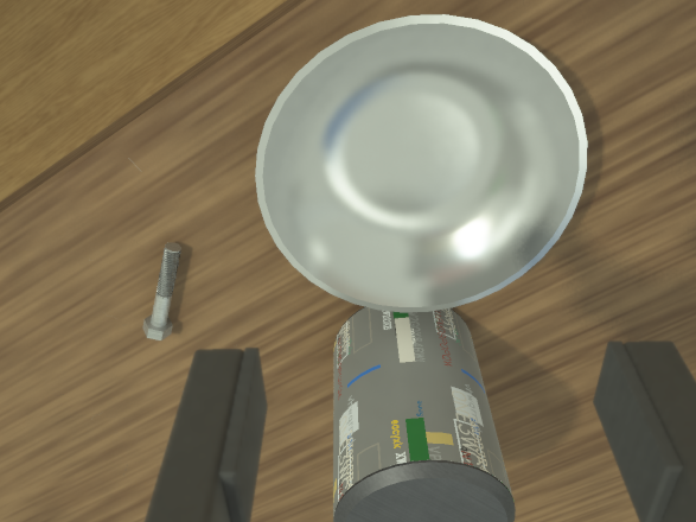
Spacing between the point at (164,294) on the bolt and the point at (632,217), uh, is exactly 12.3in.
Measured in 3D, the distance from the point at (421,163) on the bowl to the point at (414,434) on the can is 6.2in.
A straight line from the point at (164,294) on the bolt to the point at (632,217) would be 12.3in long.
